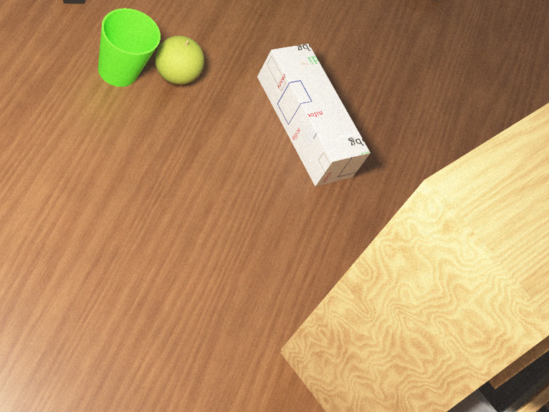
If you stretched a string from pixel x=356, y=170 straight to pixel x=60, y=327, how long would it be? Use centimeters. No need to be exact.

51 centimeters

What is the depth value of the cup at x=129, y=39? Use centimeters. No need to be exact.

146 centimeters

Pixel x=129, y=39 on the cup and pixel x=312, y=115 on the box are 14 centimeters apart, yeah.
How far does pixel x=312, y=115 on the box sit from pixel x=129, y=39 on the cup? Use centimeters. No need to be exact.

14 centimeters

